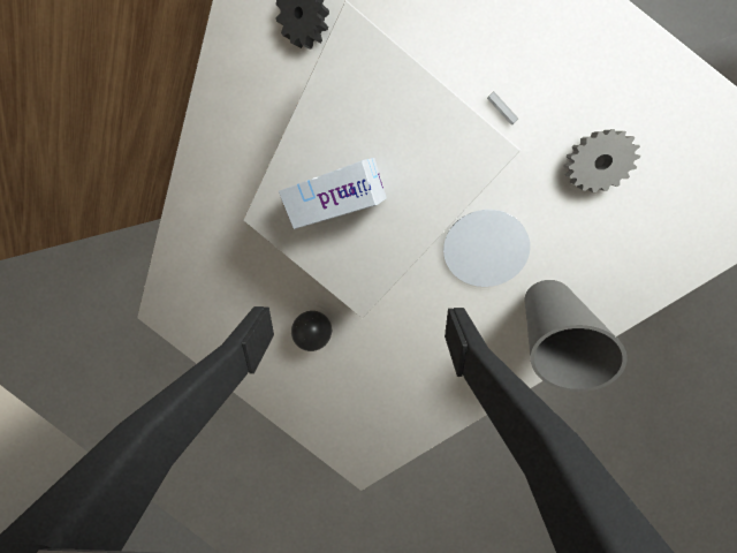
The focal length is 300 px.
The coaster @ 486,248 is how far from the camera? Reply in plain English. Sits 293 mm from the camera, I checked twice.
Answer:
From what you told me, 293 mm.
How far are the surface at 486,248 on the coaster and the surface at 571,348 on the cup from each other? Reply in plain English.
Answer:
Straight line: 114 mm.
